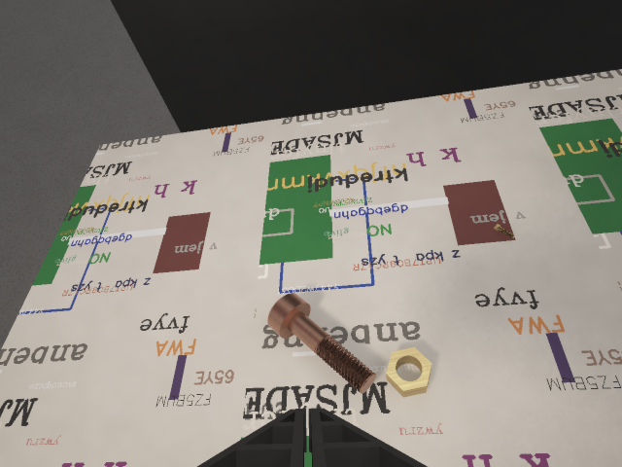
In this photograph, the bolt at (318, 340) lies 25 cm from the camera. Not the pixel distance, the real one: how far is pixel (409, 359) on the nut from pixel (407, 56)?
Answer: 46 cm
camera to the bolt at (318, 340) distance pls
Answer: 25 cm
